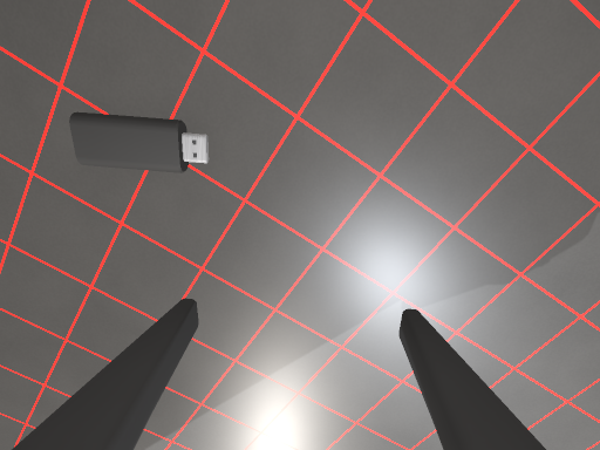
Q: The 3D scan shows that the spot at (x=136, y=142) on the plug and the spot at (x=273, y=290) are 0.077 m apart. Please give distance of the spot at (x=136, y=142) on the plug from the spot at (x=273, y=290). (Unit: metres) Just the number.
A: 0.077
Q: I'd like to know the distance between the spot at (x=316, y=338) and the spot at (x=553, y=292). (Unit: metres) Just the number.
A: 0.102
